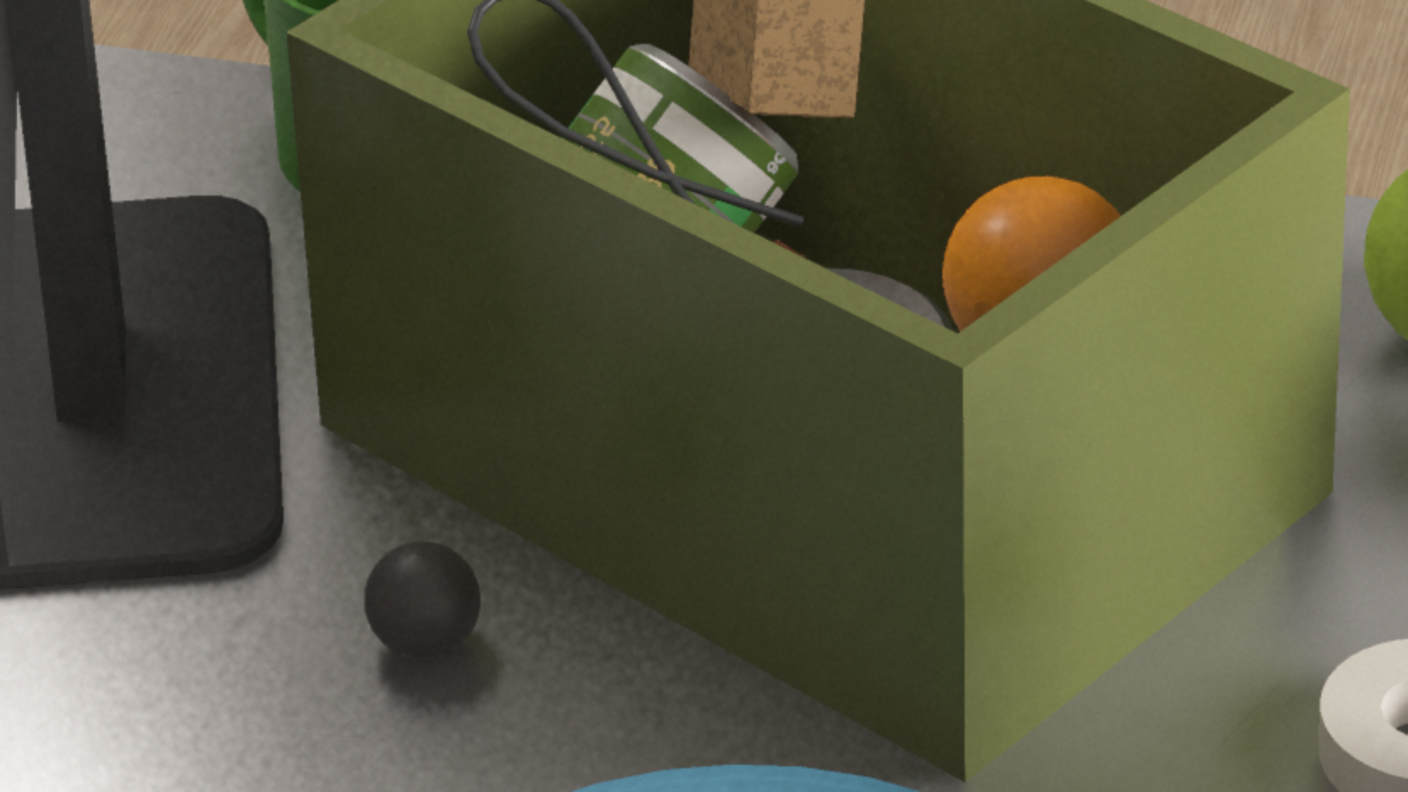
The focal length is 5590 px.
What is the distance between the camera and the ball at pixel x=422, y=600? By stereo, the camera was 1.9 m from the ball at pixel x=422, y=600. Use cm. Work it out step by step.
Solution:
Depth ≈ 190.0 cm, as given
There's nothing to calculate: the depth is 190.0 cm.
